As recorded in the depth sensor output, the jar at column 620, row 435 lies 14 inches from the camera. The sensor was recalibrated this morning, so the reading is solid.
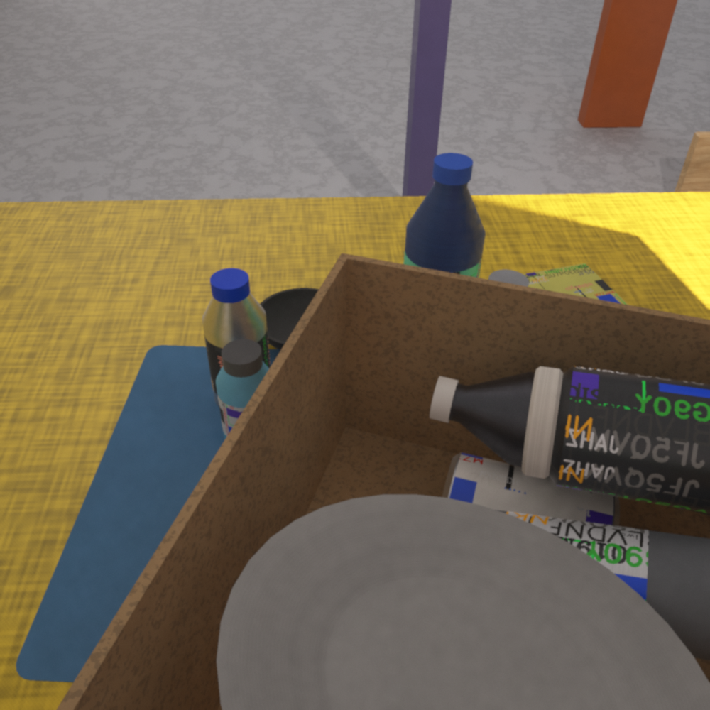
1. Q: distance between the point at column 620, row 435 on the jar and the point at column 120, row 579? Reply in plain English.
Straight line: 13.3 inches.
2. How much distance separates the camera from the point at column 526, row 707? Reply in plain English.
That's 11.2 inches.
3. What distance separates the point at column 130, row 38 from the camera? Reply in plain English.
133.9 inches.
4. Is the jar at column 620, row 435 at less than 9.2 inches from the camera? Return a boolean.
False
